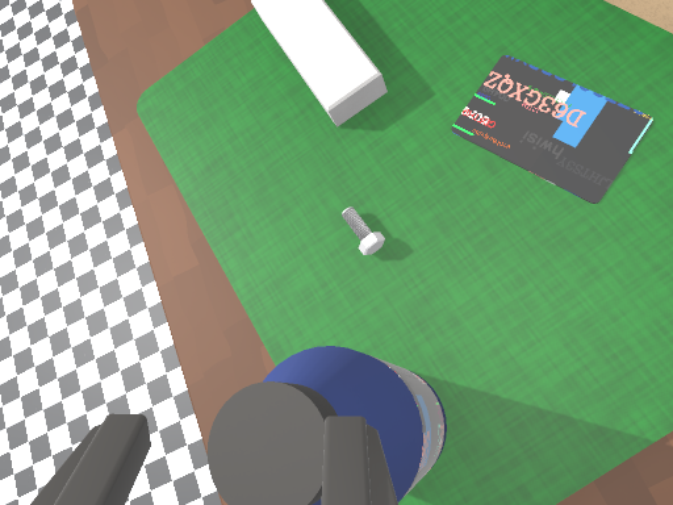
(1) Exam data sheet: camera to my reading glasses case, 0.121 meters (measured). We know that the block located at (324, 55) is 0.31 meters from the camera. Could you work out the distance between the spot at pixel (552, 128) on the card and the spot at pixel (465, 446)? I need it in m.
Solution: 0.168 meters
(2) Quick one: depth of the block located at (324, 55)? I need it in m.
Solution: 0.31 meters
